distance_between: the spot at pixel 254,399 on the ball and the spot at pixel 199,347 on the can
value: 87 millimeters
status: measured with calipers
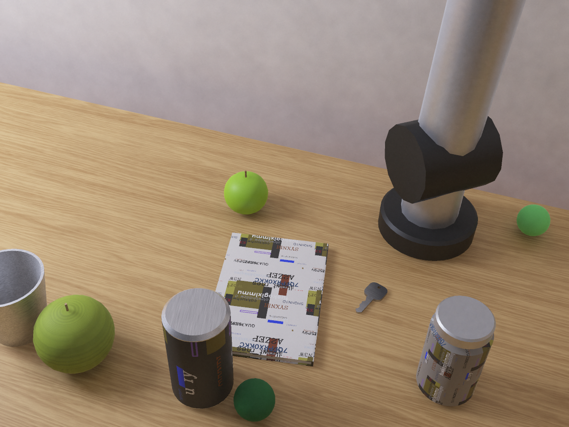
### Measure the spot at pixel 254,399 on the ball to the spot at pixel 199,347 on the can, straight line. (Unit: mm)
87 millimeters

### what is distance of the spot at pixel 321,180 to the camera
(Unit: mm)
979 millimeters

